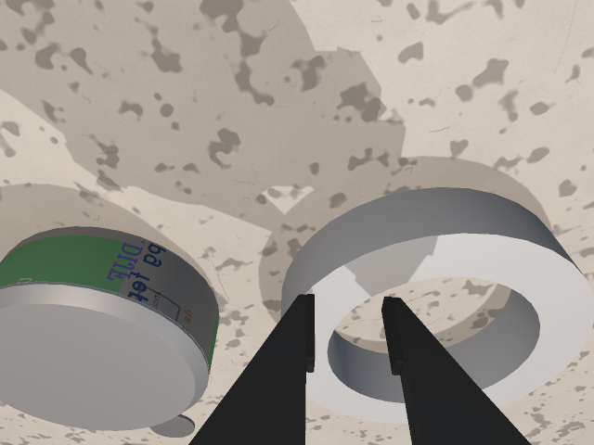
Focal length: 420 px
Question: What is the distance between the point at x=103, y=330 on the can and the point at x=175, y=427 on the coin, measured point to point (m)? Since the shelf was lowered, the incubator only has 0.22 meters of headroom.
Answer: approx. 0.135 meters

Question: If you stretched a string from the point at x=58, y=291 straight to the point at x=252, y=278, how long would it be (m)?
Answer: approx. 0.068 meters

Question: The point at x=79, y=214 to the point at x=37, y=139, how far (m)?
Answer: approx. 0.029 meters

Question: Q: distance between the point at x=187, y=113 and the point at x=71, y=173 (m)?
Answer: approx. 0.045 meters

